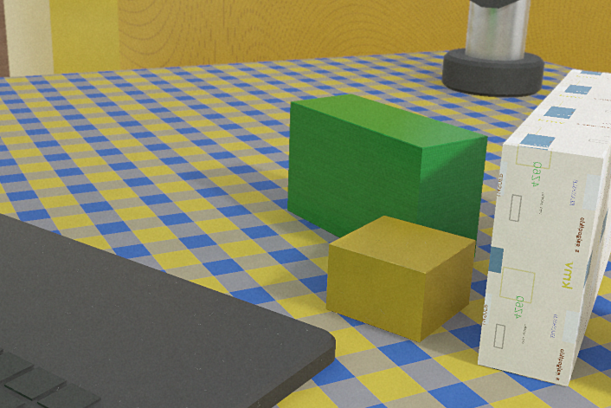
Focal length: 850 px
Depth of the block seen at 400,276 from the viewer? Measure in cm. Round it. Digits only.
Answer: 38
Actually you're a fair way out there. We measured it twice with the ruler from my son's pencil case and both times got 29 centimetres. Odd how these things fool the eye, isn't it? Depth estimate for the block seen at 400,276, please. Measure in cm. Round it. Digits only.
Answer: 29
